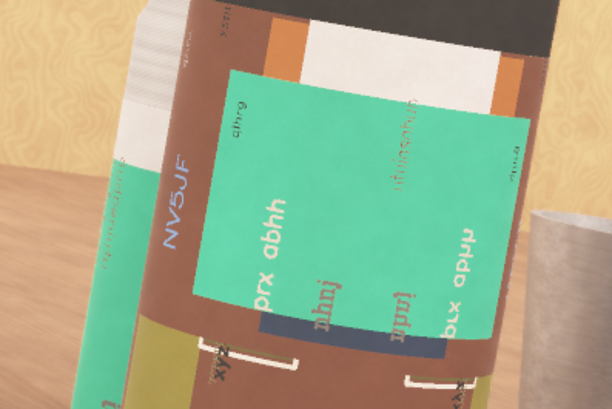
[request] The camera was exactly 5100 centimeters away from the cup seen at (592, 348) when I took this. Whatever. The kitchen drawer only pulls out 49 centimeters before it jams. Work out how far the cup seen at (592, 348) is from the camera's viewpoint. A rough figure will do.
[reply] About 103 centimeters, going by the photo. Is 5100 centimeters a typo?
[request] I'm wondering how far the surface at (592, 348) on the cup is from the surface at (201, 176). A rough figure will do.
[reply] About 42 centimeters, straight-line.
